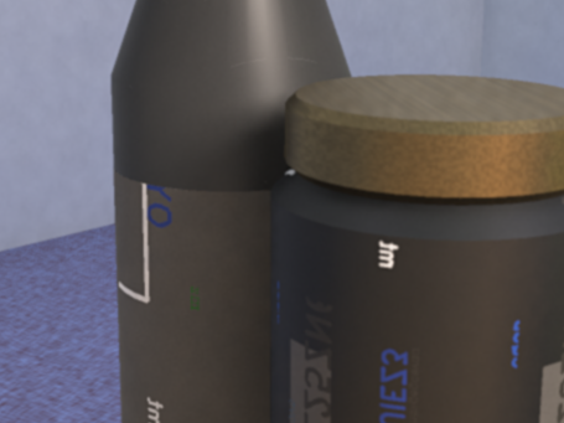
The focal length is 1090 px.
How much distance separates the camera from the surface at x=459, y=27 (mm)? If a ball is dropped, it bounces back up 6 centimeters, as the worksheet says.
4277 millimeters

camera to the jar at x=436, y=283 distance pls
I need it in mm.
191 millimeters

